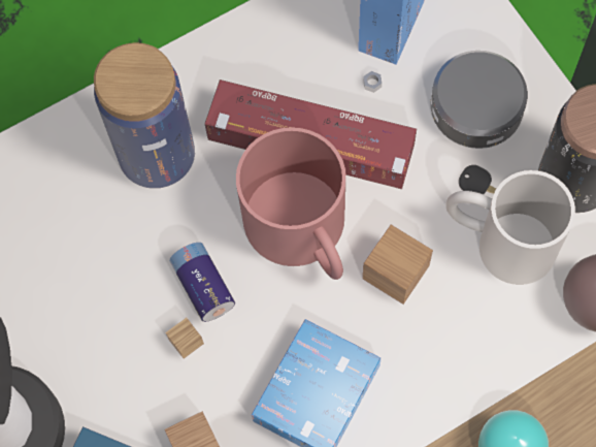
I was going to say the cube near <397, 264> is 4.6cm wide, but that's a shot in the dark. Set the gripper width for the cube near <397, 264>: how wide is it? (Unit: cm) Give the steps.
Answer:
Depth ≈ 112.1 cm
Edge pixels: (374, 249), (419, 279)
Span in pixels = sqrt((419 - 374)^2 + (279 - 249)^2) = 54 px
Focal length ≈ 1330 px
Real span = depth * span in pixels / focal length = 112.1 * 54 / 1330 = 4.6 cm
